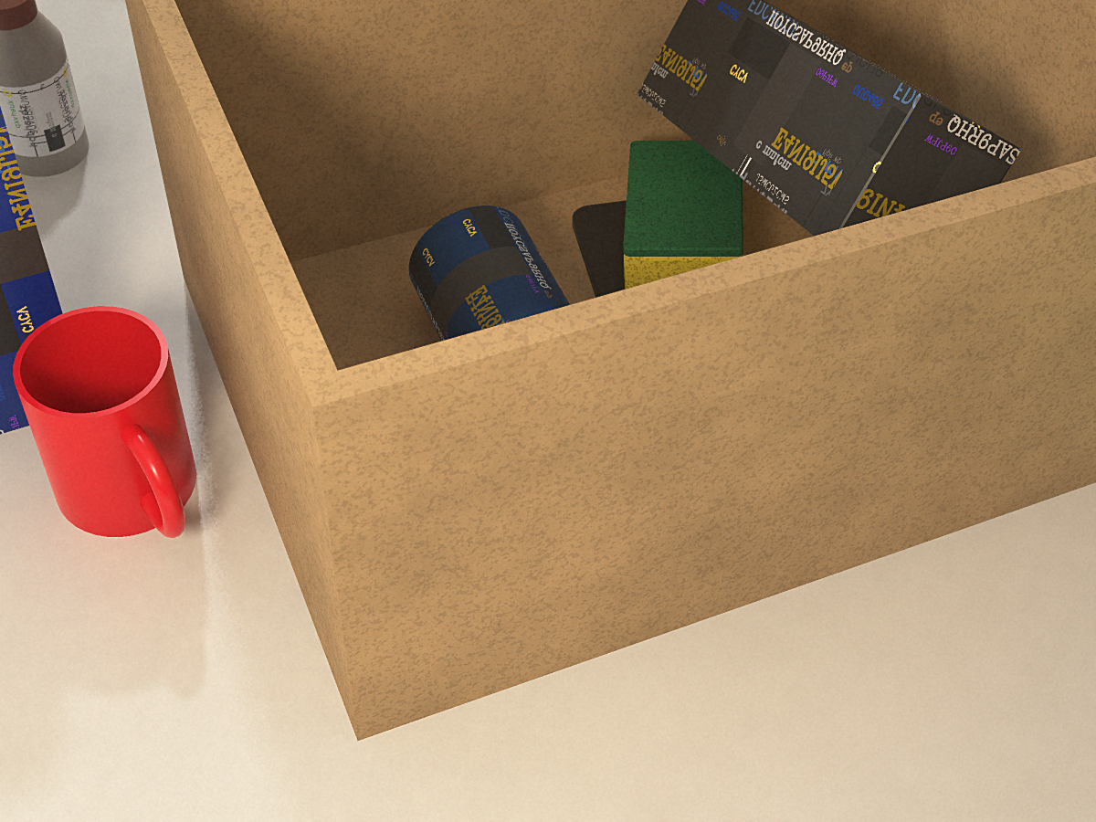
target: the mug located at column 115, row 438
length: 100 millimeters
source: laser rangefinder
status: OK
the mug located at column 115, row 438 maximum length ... 100 millimeters
